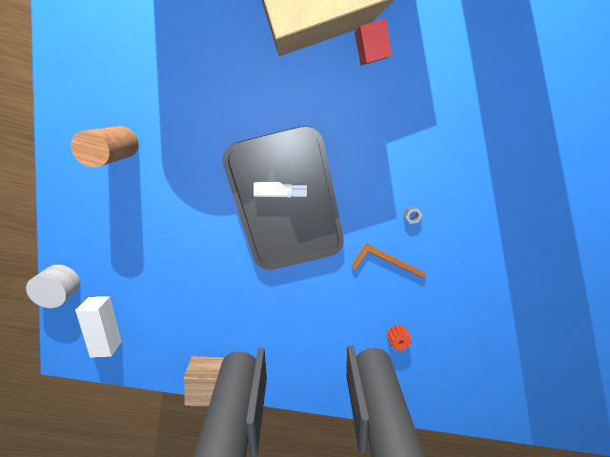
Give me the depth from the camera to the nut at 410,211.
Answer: 13.7 inches
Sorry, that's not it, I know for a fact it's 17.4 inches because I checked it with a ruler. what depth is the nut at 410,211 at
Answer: 17.4 inches
